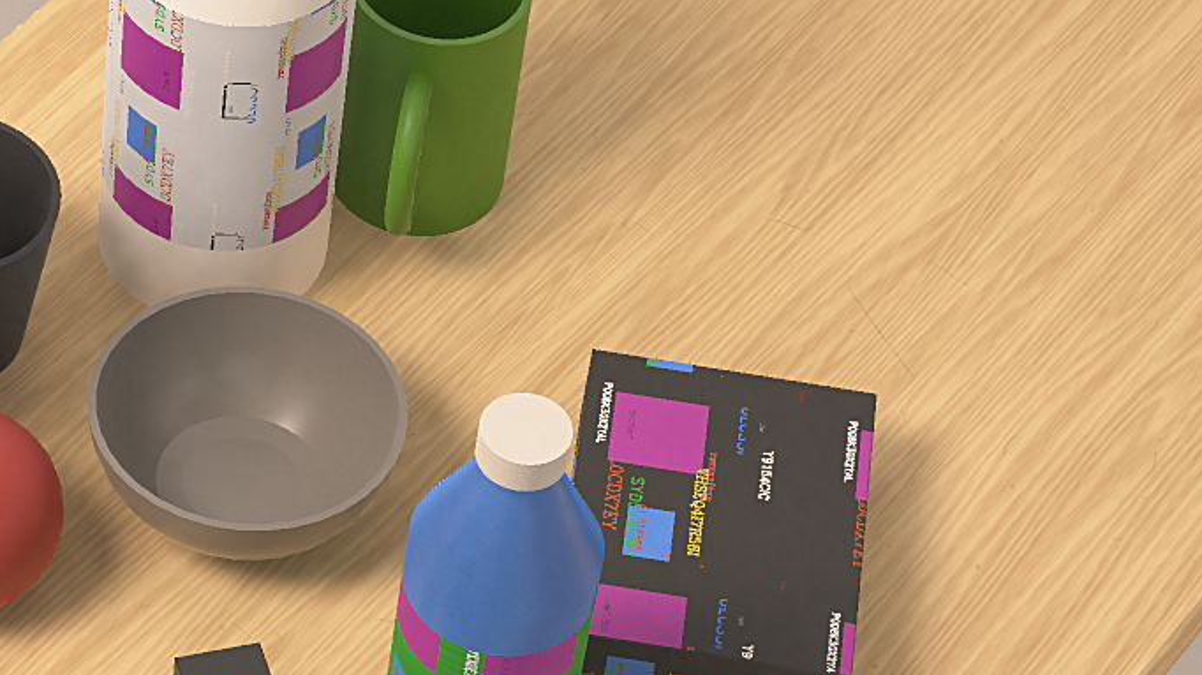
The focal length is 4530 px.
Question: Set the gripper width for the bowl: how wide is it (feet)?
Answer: Roughly 0.4 ft

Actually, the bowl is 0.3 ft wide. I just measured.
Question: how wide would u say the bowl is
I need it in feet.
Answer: 0.3 ft

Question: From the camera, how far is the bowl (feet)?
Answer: Roughly 4.4 ft

